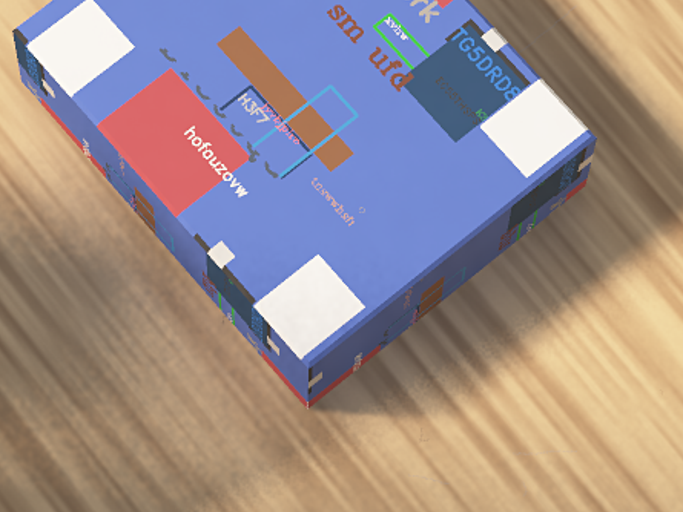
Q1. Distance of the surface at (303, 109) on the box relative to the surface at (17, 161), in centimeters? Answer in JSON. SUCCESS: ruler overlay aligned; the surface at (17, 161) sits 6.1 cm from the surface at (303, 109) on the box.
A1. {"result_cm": 6.1}

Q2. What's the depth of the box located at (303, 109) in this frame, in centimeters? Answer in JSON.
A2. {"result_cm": 66.6}

